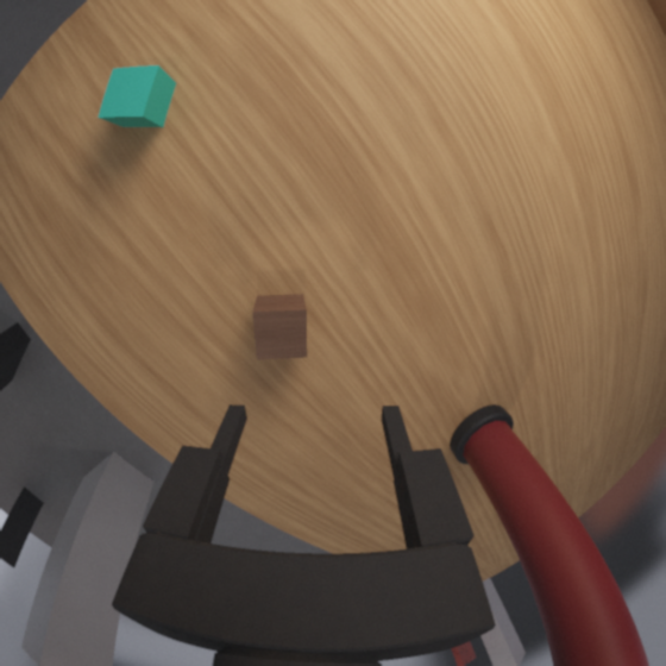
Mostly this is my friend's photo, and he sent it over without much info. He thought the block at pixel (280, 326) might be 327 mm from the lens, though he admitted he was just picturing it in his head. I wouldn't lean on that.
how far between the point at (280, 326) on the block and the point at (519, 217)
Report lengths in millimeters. 243 mm
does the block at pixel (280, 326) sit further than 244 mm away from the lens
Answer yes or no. no
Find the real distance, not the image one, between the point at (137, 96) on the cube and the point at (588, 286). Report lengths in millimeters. Roughly 490 mm in a straight line.
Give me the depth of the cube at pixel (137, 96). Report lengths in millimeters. Looks like 124 mm.
